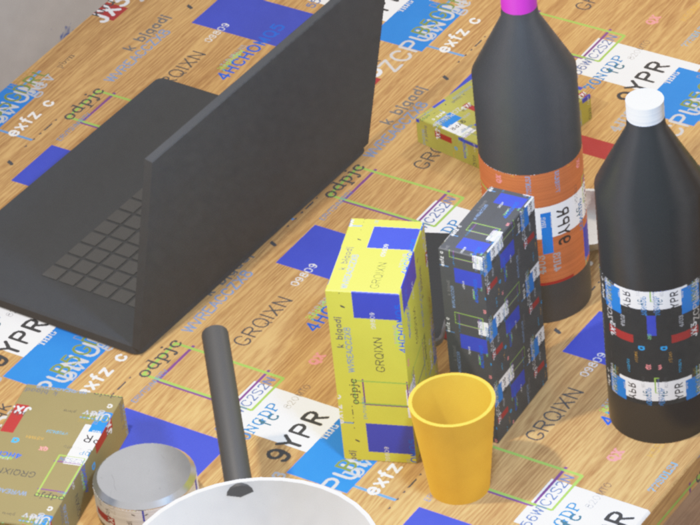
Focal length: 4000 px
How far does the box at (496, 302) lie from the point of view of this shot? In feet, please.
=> Somewhere near 10.6 feet.
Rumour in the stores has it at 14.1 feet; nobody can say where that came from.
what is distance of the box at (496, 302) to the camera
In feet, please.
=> It's about 10.6 feet away.
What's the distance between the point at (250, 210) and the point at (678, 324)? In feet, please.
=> About 1.5 feet.
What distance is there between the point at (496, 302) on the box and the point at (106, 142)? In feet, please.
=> approx 1.9 feet
